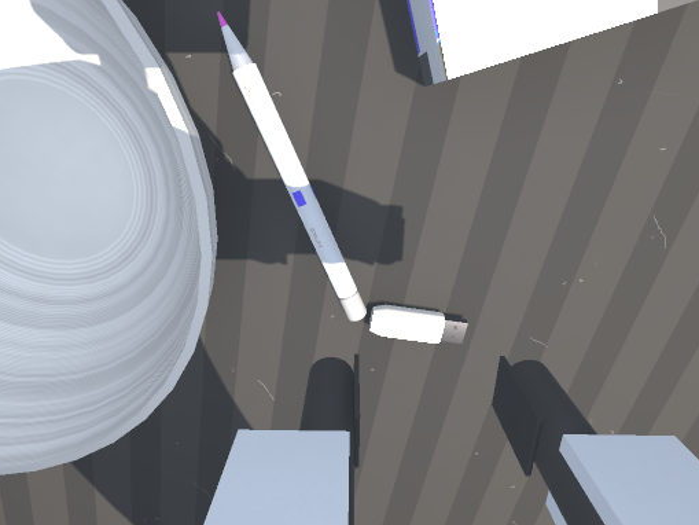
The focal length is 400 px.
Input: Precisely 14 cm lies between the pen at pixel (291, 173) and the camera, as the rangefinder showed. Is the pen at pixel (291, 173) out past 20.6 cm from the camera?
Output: no
